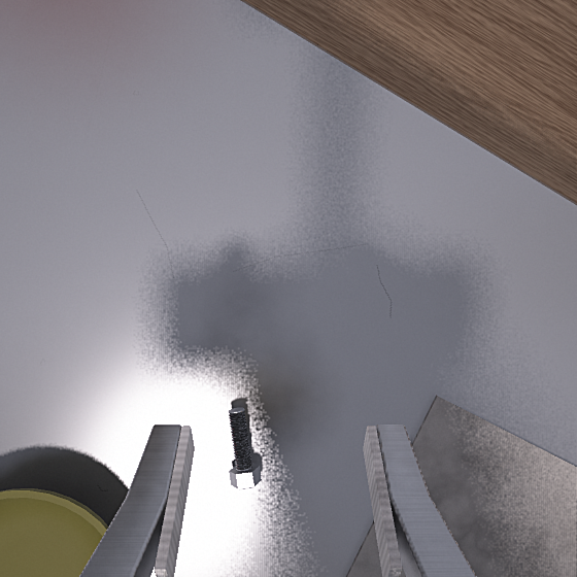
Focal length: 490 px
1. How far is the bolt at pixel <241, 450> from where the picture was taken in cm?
approx. 22.2 centimetres
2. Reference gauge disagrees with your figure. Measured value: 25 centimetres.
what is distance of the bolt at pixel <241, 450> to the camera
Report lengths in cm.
25 centimetres
